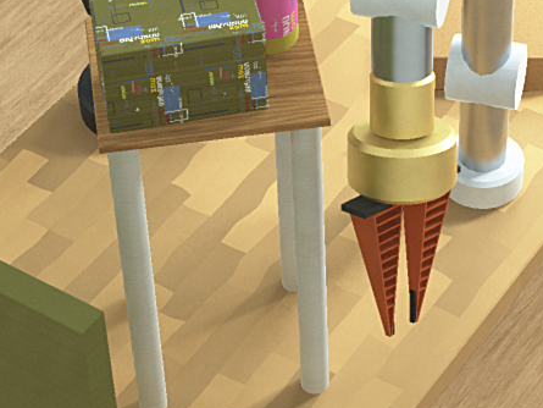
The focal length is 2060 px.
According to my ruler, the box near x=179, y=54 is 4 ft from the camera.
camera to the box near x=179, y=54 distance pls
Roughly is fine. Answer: 4 ft
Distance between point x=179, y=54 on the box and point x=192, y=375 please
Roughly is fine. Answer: 1 ft
